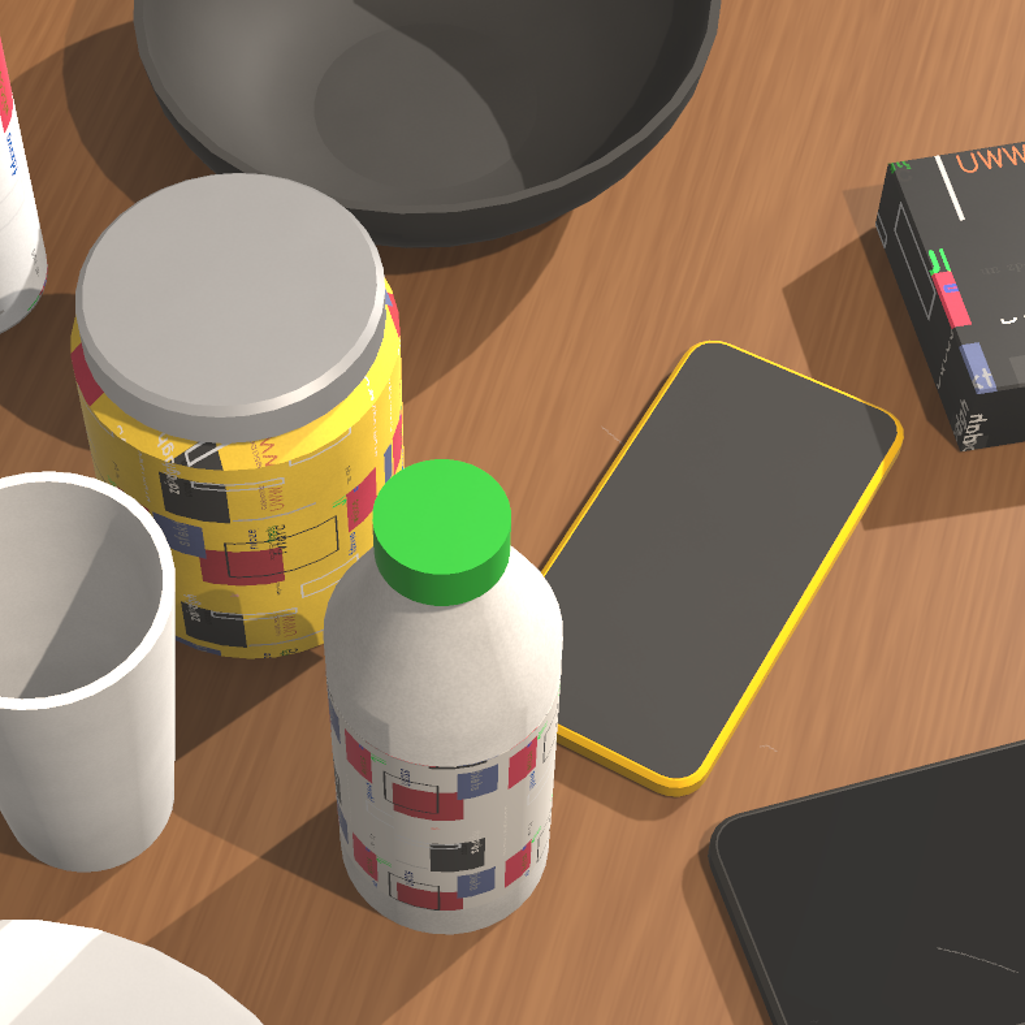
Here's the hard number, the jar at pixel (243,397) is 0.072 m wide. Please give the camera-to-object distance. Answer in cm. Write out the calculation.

True size ≈ 7.2 cm (given)
Opposite edges: (85, 420), (401, 411)
Apparent size = sqrt((401 - 85)^2 + (420 - 411)^2) = 316 px
Focal length ≈ 2540 px
Distance = focal length * true size / apparent size = 2540 * 7.2 / 316 = 57.9 cm
